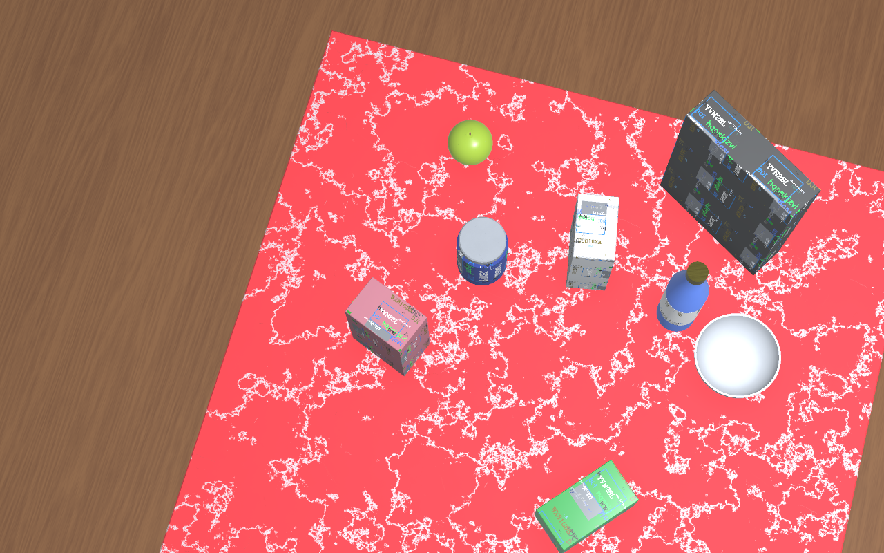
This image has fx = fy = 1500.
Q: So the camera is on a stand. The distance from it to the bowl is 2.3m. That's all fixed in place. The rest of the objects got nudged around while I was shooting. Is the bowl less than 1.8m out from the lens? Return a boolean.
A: false
